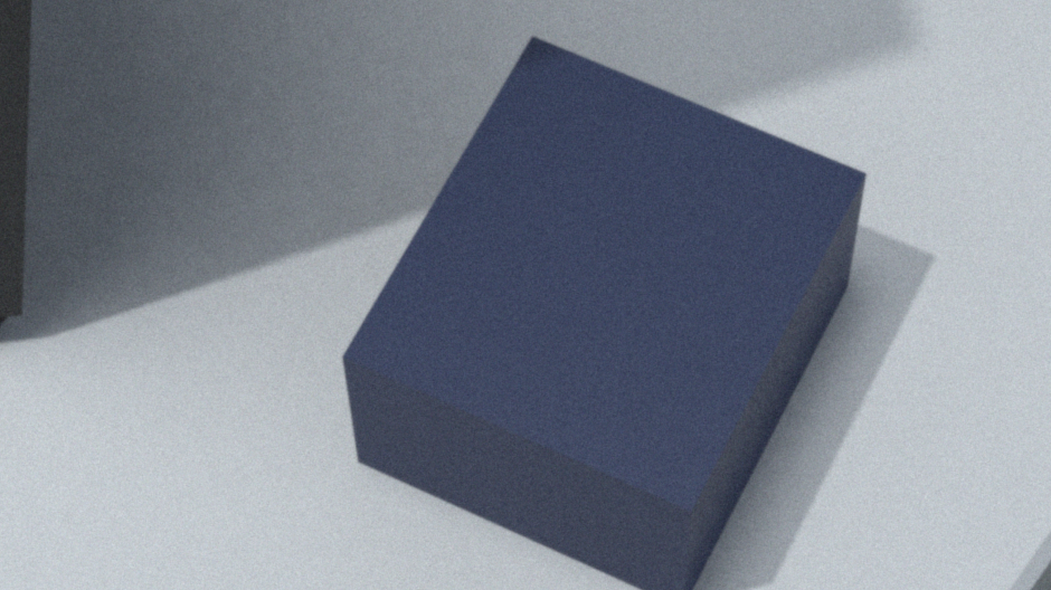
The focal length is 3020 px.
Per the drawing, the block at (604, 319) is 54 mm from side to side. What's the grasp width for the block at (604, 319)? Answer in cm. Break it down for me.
Physical span: about 5.4 cm (as stated)
So the width is 5.4 cm.
